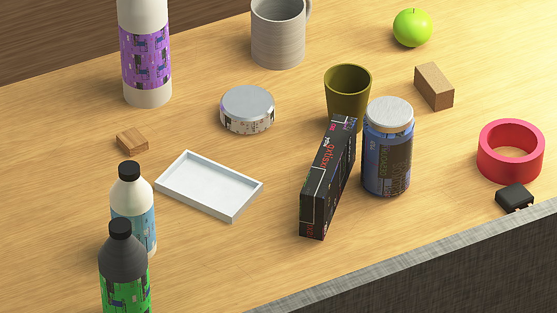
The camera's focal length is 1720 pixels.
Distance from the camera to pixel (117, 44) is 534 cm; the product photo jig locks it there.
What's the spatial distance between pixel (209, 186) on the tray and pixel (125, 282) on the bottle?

43 cm

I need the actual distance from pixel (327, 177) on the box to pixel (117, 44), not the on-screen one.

227 cm

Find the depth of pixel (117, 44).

534 cm

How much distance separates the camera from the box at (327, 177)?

318 cm

